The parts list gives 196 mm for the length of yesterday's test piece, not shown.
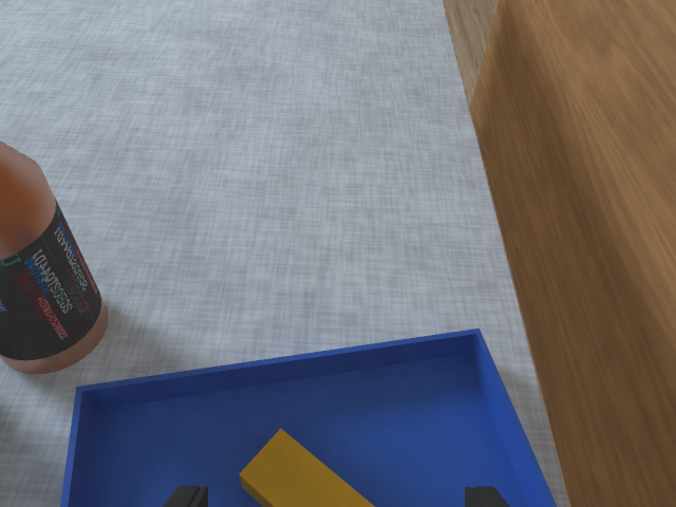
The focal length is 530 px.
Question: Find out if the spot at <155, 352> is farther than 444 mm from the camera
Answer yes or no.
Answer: no

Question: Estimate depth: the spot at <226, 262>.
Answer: 350 mm

